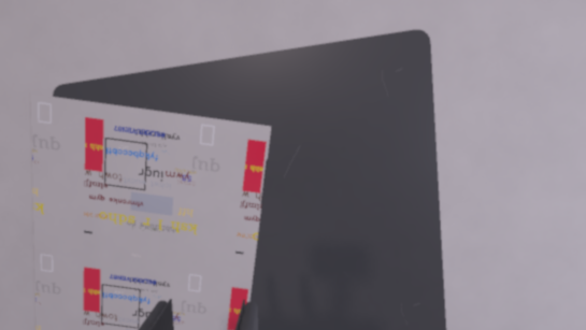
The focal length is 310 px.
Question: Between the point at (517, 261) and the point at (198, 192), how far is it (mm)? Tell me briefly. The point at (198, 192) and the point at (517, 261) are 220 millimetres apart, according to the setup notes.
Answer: The distance from the point at (198, 192) to the point at (517, 261) is 220 millimetres.

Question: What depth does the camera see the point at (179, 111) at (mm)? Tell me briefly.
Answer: Relative to the camera, the point at (179, 111) sits at a depth of 193 millimetres.

